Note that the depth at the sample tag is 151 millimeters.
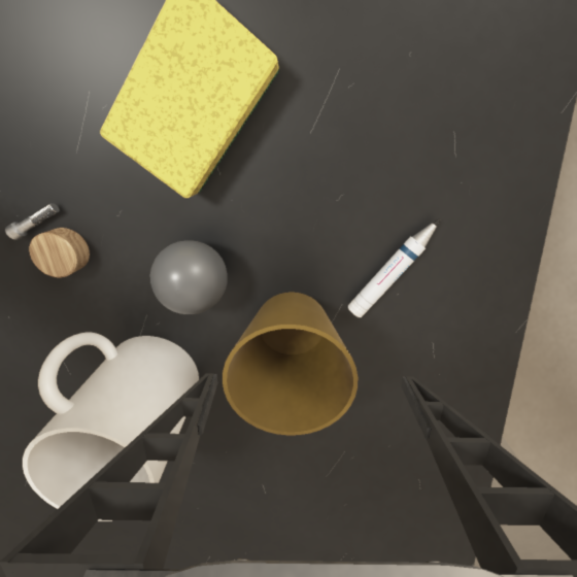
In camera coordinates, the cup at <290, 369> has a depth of 300 millimeters.
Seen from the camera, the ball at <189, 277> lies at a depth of 234 millimeters.
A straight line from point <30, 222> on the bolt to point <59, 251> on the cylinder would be 34 millimeters long.
